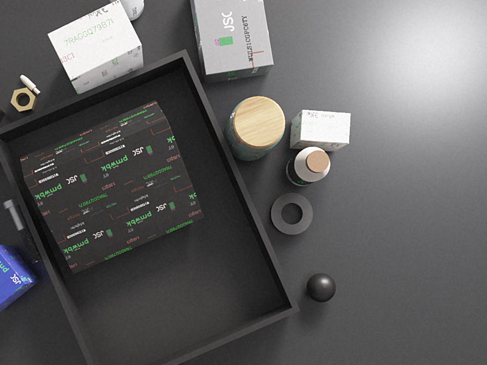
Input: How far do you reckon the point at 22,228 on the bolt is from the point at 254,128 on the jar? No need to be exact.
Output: 0.37 m.
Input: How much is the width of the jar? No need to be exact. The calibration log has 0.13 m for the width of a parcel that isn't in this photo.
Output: 0.07 m.
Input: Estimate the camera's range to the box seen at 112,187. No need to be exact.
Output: 1.07 m.
